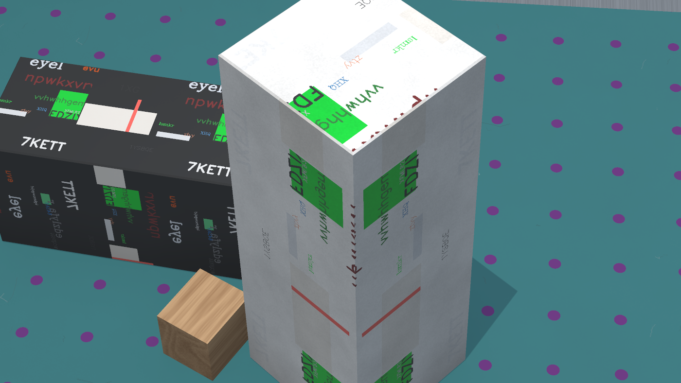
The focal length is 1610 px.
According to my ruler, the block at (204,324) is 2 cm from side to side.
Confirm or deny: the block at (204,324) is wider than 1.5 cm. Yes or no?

yes

